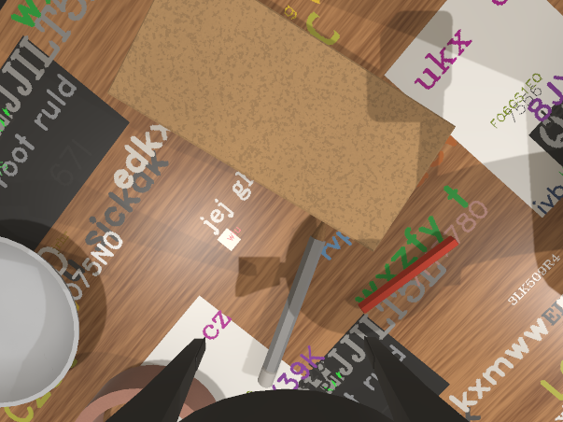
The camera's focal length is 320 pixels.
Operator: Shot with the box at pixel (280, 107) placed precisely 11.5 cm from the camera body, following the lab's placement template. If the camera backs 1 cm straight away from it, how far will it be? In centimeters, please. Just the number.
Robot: 12.5
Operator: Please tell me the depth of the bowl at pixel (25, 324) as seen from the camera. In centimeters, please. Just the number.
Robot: 20.3
